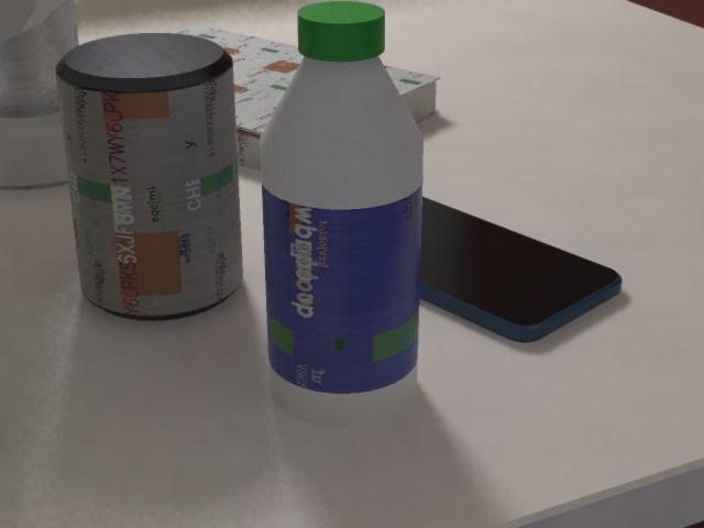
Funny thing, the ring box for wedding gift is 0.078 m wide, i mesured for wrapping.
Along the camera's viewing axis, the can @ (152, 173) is 0.483 m out.
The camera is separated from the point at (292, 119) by 0.406 m.
